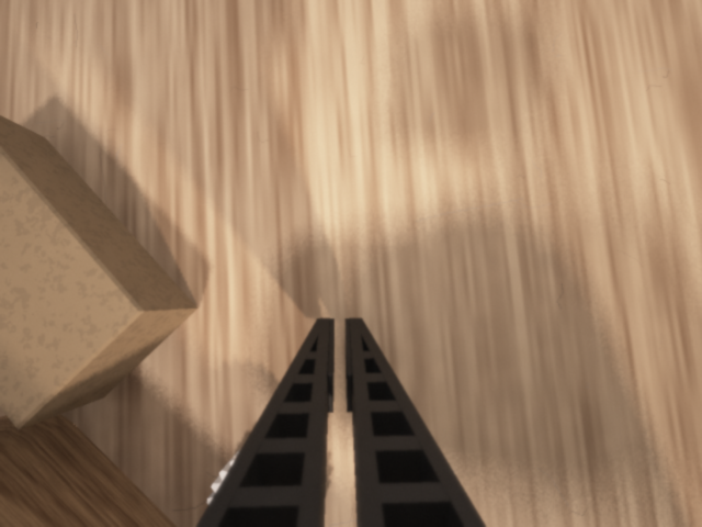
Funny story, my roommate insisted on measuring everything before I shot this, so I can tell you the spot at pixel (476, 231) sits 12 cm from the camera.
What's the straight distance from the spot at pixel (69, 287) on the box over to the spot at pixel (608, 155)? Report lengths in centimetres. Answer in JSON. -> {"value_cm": 17.1}
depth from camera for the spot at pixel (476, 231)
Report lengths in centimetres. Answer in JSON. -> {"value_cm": 12}
